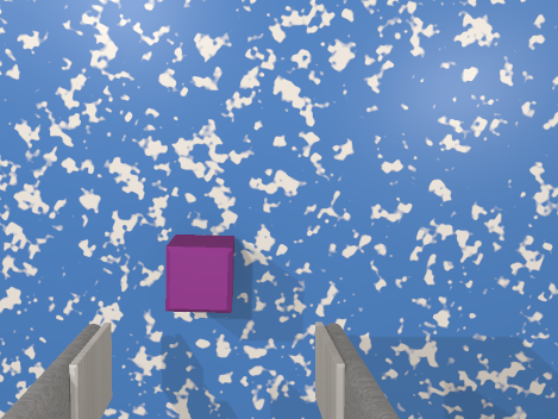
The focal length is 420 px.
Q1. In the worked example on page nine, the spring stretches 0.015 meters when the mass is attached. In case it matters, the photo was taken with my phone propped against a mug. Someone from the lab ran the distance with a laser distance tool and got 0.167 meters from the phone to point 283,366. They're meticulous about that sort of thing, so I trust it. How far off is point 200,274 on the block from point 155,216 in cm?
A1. 3.3

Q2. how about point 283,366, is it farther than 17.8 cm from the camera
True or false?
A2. False.

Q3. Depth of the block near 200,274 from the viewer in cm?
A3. 13.6

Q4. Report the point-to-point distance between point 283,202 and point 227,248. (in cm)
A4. 3.1

